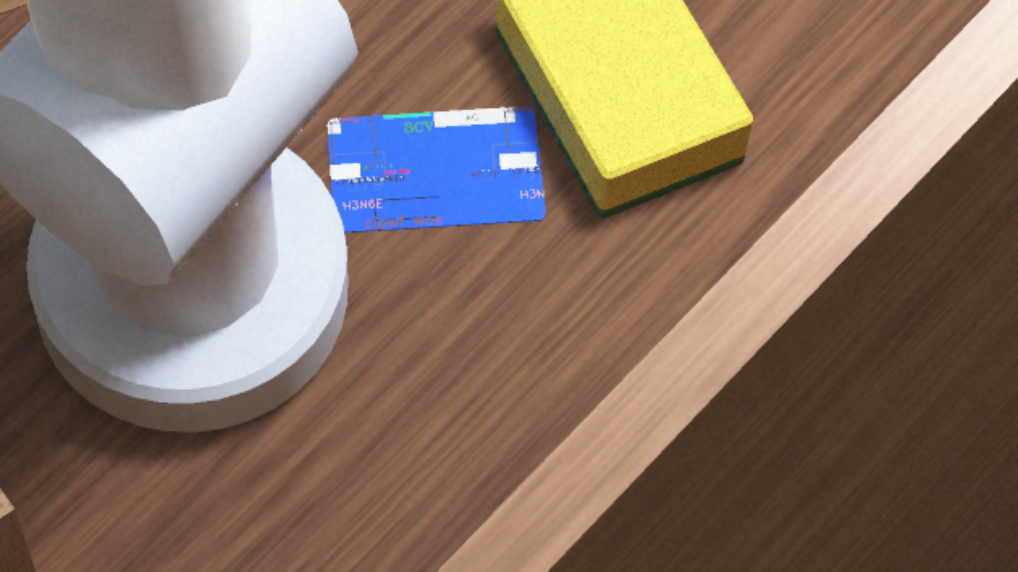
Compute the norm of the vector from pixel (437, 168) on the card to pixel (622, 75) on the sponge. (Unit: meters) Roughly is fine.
0.09 m

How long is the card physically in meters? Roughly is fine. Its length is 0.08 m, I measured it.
0.08 m

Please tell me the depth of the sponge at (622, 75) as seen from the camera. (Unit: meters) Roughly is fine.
1.01 m

